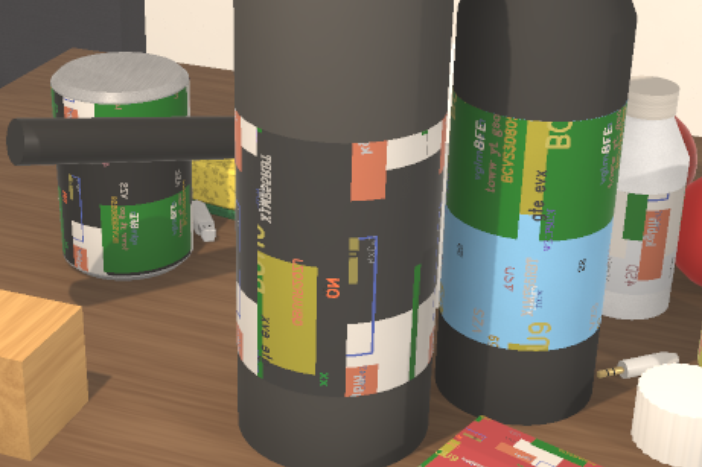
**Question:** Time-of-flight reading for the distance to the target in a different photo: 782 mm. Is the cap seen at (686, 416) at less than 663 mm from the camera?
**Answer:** yes

